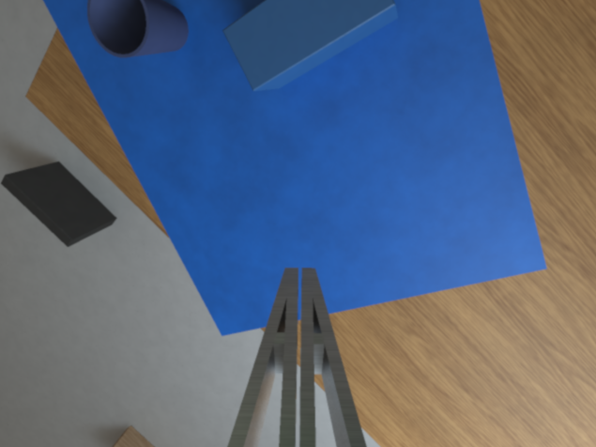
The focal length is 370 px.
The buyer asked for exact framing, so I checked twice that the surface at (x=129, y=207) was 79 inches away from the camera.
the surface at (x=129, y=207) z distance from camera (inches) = 79
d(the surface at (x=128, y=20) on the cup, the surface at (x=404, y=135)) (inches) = 16
